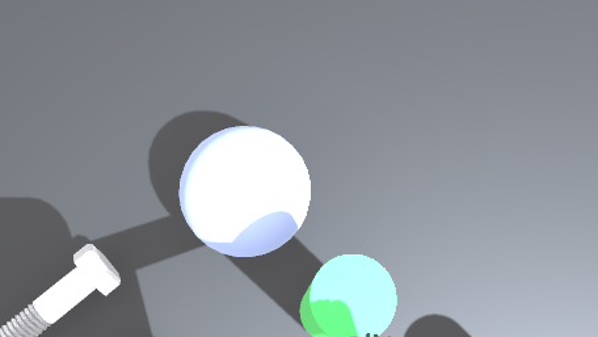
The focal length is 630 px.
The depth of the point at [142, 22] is 24.6 cm.
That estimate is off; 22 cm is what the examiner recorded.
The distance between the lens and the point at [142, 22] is 22 cm.
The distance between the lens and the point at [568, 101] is 21.8 cm.
